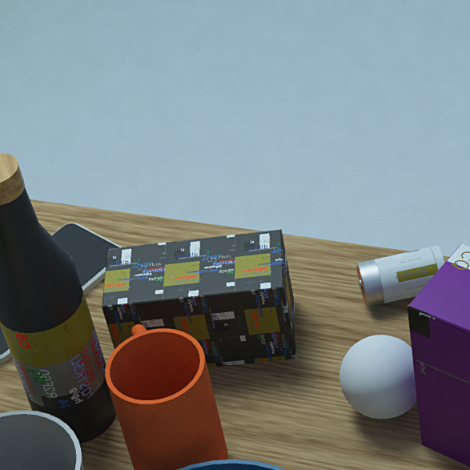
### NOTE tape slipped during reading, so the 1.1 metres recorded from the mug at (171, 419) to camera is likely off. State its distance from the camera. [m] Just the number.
0.927

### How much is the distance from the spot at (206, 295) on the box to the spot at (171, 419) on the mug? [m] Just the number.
0.117

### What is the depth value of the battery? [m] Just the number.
1.057

